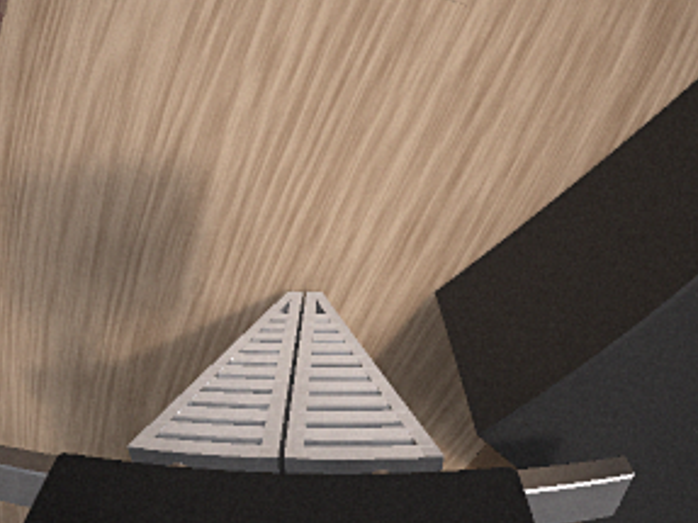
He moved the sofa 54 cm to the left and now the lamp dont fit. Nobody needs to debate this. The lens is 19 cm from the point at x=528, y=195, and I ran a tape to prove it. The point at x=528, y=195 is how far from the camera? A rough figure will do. 19 cm
